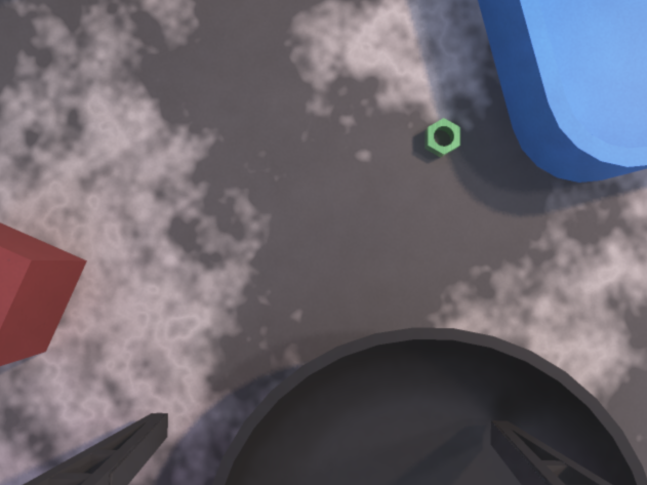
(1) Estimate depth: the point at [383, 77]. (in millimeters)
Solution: 164 millimetres
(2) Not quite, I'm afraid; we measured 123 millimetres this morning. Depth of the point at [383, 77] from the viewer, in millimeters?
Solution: 123 millimetres
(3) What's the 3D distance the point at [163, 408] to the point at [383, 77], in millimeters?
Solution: 93 millimetres
